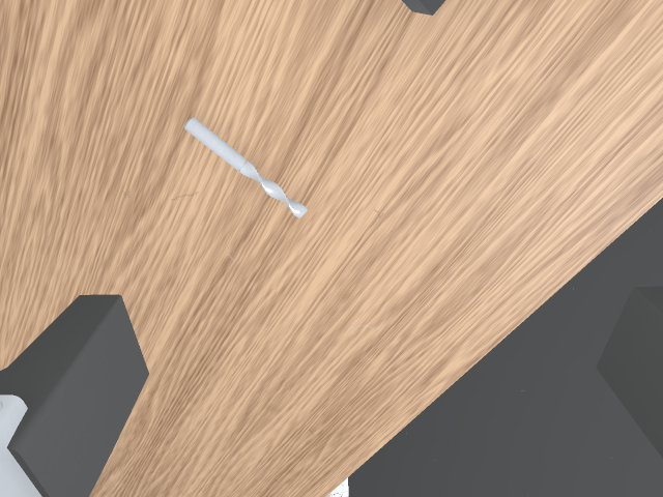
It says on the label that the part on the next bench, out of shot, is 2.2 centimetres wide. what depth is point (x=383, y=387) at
24.1 centimetres.

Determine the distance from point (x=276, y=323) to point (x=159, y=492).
19.3 centimetres.

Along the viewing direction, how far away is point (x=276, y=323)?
21.4 centimetres.

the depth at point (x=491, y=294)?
20.4 centimetres.

